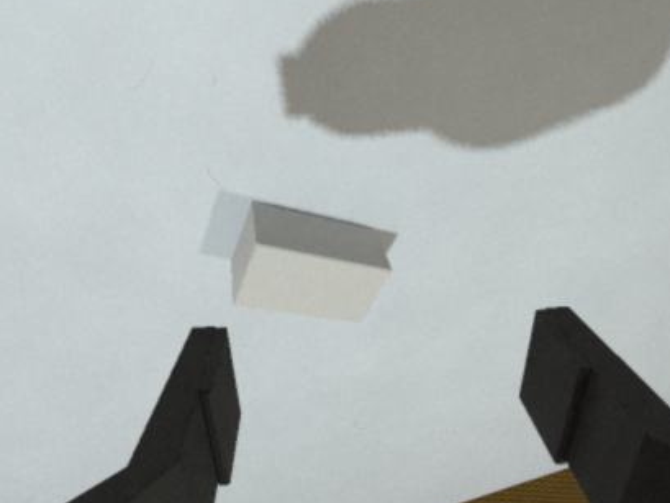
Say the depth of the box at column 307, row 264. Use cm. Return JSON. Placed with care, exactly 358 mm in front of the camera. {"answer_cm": 35.8}
